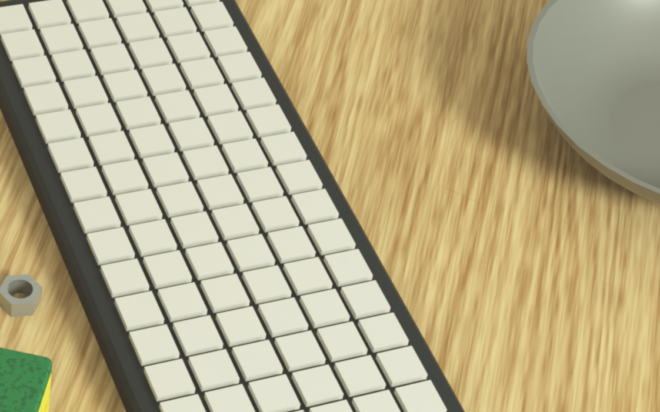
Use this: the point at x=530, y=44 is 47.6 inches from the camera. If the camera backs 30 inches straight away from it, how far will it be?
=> 77.6 inches
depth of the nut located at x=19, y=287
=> about 41.8 inches
